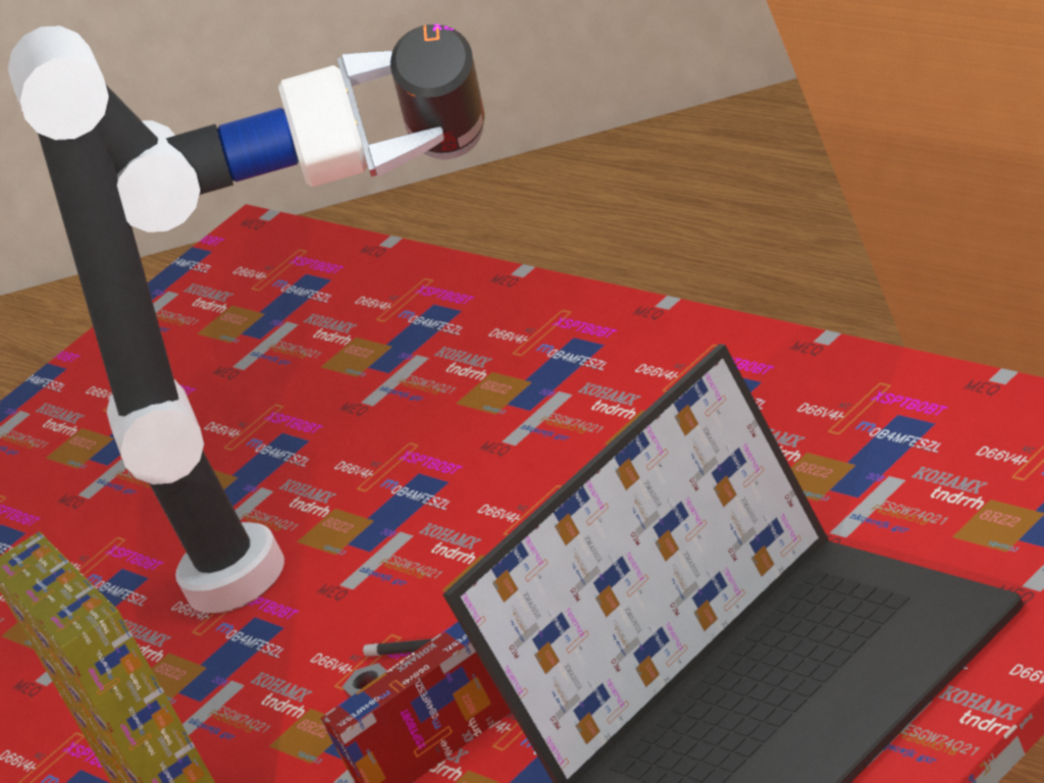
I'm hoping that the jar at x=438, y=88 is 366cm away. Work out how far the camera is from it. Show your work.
Real span ≈ 7.3 cm
Edges: (398, 101), (478, 82)
Apparent span = √((478 − 398)² + (101 − 82)²) = 82 px
Focal length ≈ 3560 px
Depth = focal length × real span / apparent span = 3560 × 7.3 / 82 = 316.9 cm
